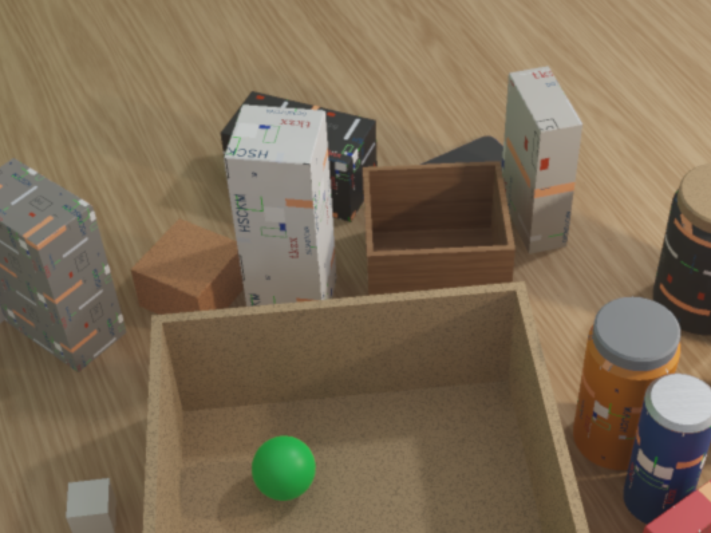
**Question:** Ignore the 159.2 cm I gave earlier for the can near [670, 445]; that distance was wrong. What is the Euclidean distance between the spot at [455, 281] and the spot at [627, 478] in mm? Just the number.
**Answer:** 235

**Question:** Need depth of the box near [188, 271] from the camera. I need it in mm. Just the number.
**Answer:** 1070

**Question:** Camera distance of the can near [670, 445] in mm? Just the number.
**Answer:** 849

